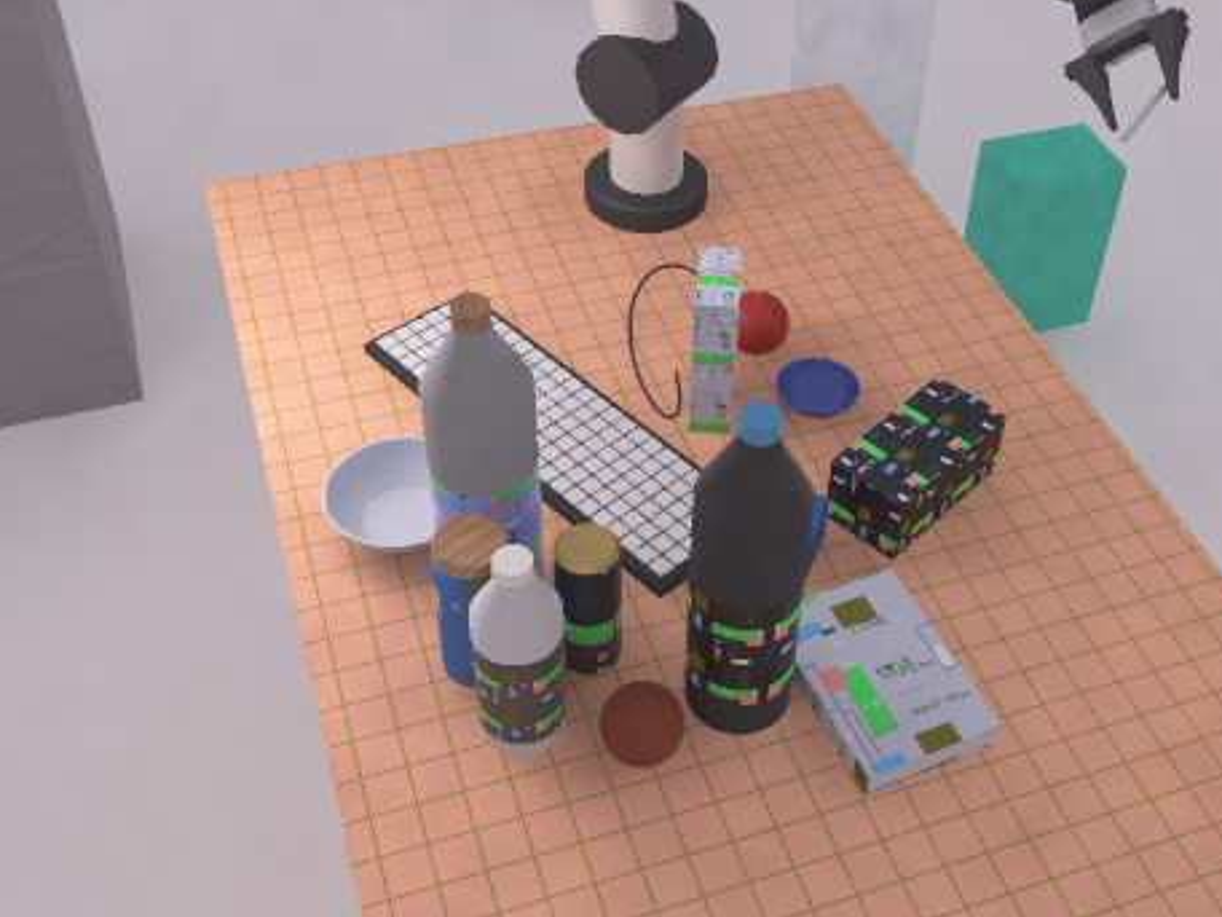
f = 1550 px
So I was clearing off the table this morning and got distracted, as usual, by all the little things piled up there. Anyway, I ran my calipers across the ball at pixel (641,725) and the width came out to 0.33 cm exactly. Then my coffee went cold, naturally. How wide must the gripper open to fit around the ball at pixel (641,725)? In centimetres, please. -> 0.33 cm can't be right. It looks like about 6.2 cm.
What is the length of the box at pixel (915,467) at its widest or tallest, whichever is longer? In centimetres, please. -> 17.7 cm.
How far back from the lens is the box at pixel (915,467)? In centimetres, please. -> 137.2 cm.
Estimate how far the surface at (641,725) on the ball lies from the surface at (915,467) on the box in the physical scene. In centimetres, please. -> 35.6 cm.
